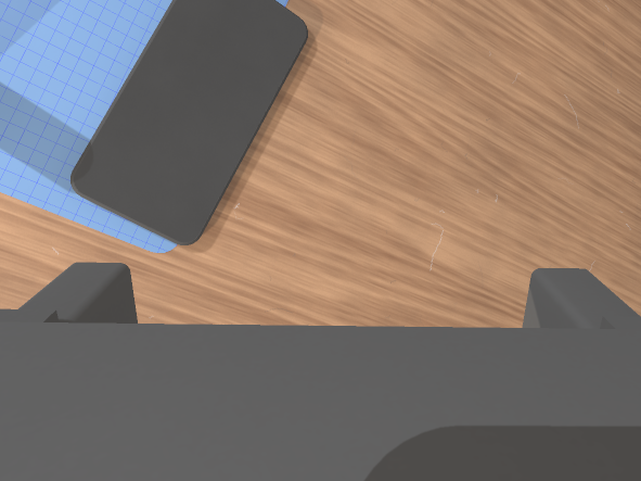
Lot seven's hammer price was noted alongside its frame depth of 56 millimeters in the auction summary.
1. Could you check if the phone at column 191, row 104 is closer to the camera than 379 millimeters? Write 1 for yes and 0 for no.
1
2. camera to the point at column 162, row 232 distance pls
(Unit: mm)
292 millimeters
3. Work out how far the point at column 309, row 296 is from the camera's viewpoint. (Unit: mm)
330 millimeters
